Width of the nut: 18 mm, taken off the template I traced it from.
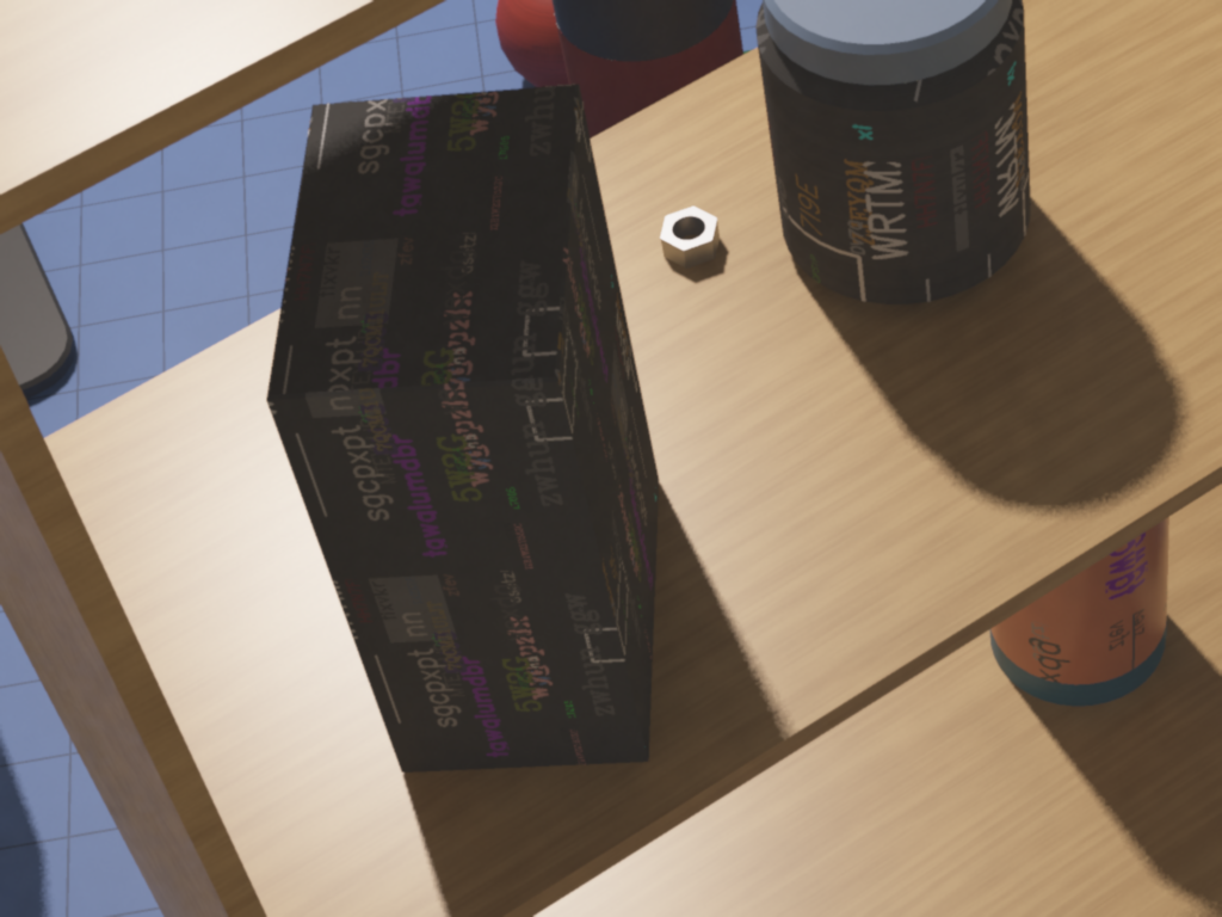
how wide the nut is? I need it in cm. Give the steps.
True span: about 1.8 cm, as given
So the width is 1.8 cm.
